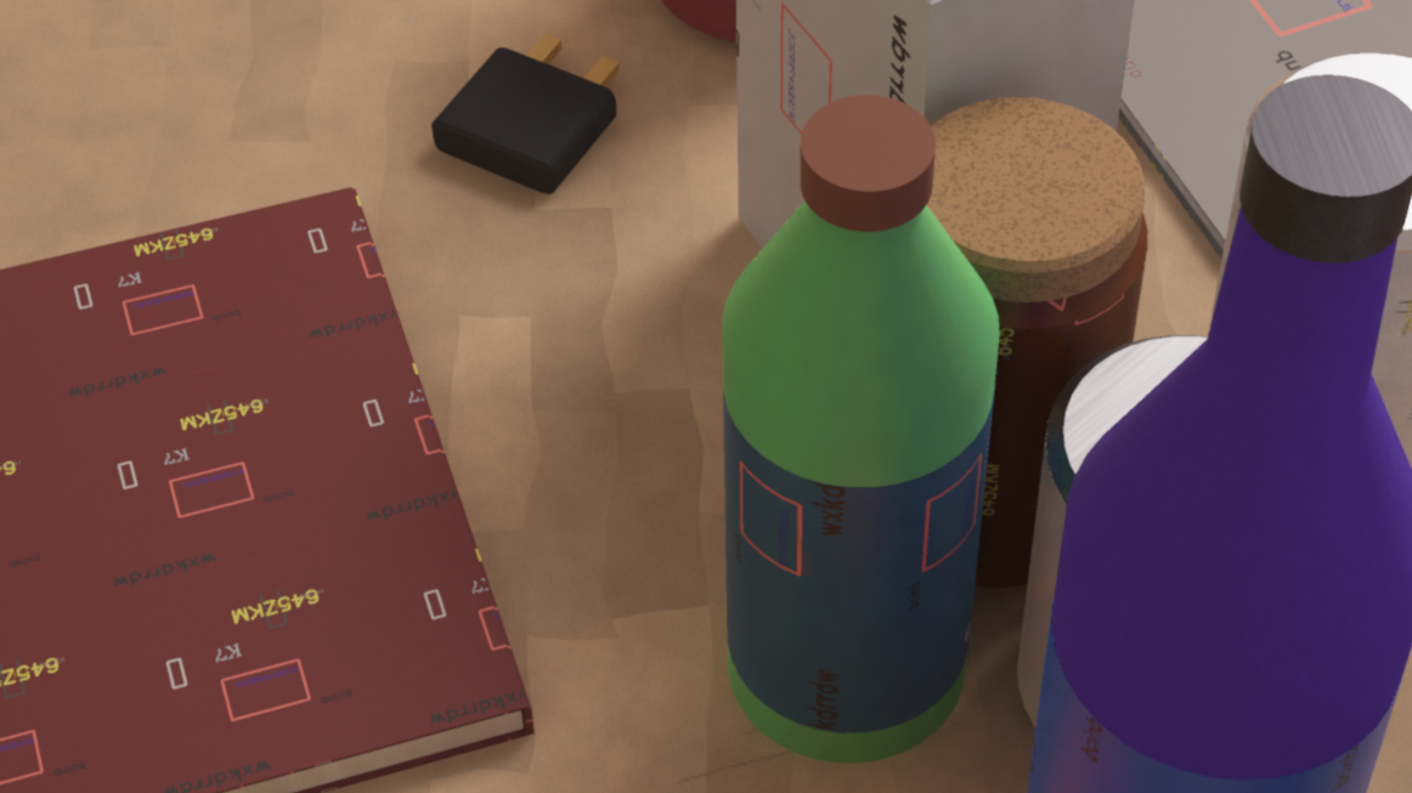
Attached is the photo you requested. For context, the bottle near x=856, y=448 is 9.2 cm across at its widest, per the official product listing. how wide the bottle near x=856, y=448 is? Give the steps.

Physical size = 9.2 cm (as stated)
There's nothing to calculate: the width is 9.2 cm.
